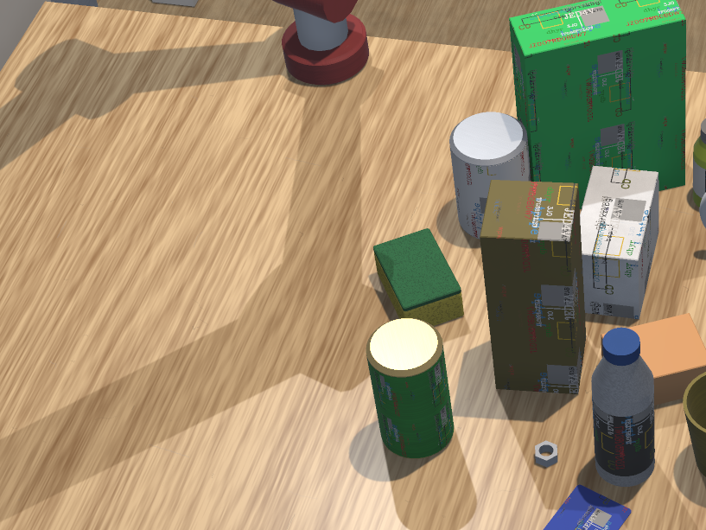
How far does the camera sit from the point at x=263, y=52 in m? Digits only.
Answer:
2.09
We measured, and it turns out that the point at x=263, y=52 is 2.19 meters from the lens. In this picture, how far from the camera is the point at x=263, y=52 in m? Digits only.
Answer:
2.19
